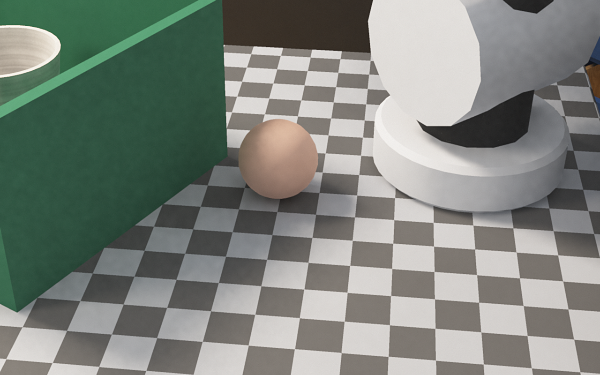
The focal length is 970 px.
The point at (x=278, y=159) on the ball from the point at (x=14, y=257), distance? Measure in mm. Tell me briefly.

Around 172 millimeters.

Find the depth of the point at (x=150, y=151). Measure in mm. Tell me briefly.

It's 607 millimeters away.

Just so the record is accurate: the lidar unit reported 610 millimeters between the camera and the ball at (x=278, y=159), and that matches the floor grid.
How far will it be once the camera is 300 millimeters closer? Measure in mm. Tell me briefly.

It works out to 310 millimeters.

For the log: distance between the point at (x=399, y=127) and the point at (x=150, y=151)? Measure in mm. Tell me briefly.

168 millimeters

